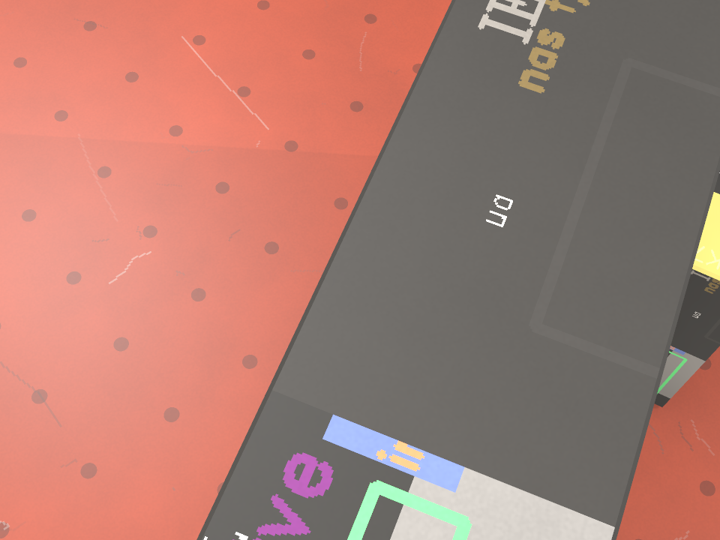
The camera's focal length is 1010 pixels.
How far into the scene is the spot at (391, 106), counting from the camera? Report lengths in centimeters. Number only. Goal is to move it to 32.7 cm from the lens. 37.1
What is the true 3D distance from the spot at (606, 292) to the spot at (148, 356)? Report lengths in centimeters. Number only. 19.5
